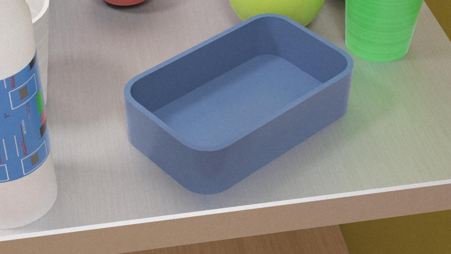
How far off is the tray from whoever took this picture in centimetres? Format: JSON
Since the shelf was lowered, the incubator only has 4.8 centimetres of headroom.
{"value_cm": 66.1}
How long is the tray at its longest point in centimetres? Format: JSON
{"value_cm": 15.9}
